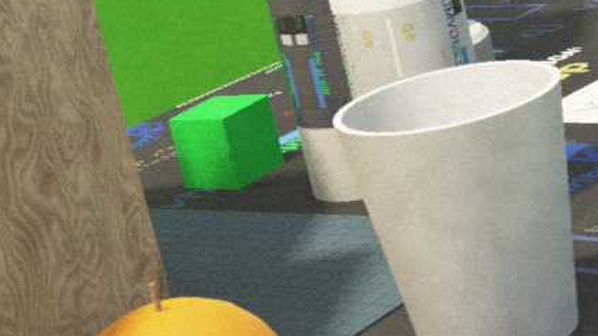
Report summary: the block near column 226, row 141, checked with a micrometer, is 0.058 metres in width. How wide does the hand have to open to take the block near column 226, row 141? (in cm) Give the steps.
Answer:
Real span = 5.8 cm (as stated)
There's nothing to calculate: the width is 5.8 cm.
